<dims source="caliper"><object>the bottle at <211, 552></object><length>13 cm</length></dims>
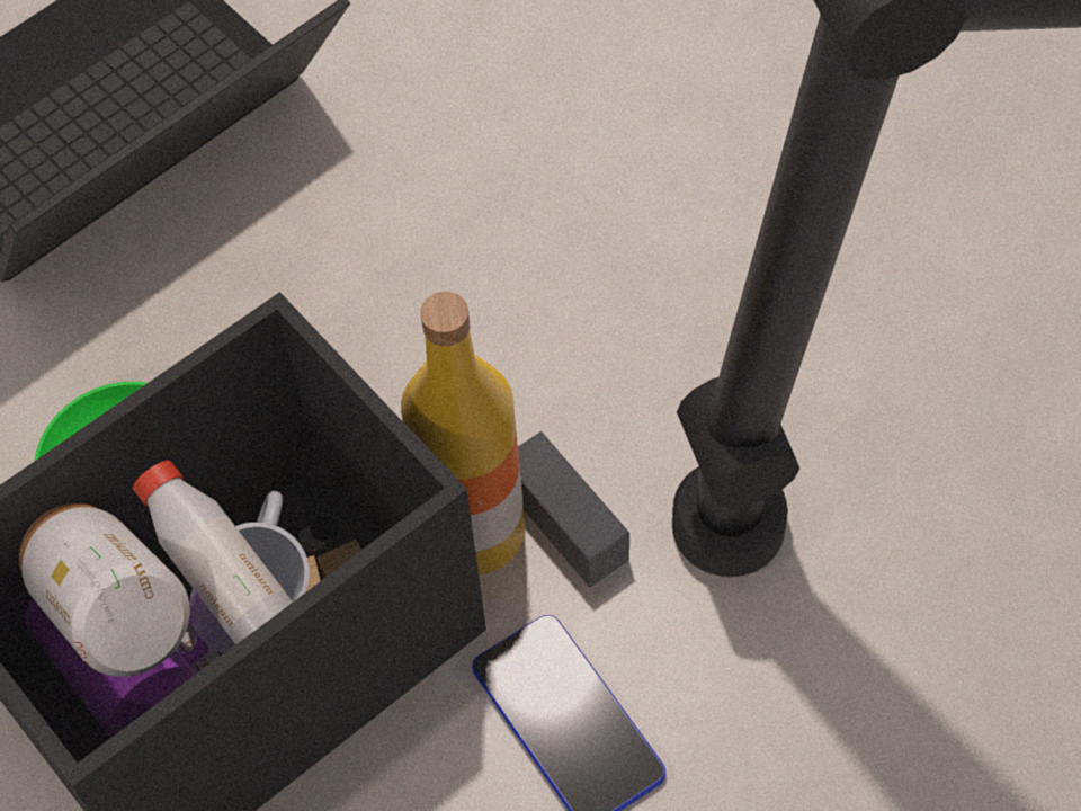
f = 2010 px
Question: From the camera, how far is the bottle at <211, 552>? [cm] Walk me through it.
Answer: Actual size ≈ 13.0 cm (as stated)
Edges: (149, 470), (263, 622)
Size in pixels = sqrt((263 - 149)^2 + (622 - 470)^2) = 190 px
Distance = focal length * actual size / size in pixels = 2010 * 13.0 / 190 = 137.5 cm
